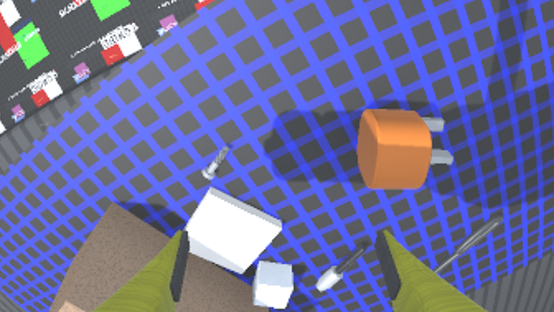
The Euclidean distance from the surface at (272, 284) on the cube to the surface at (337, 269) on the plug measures 2 in.
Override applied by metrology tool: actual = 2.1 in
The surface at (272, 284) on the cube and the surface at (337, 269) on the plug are 2.1 in apart.
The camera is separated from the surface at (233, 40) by 7.6 in.
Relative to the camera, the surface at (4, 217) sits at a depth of 9.8 in.
